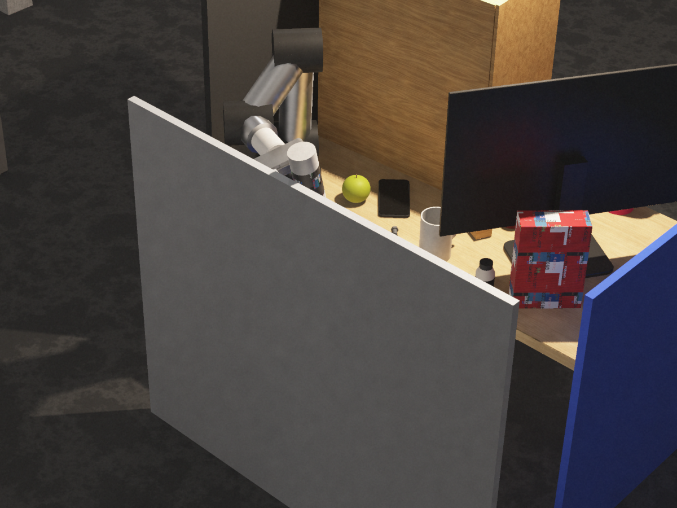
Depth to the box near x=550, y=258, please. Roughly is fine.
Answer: Around 3.3 m.
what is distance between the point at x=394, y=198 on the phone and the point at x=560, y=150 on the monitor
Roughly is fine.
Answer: My estimate is 0.5 m.
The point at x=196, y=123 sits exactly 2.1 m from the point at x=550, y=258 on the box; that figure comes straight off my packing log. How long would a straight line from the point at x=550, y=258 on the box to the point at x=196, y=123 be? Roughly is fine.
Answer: I get 2.1 m.
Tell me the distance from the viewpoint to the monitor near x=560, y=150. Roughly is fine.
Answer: The camera is 3.3 m from the monitor near x=560, y=150.
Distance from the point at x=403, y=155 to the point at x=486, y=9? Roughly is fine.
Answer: I get 0.5 m.
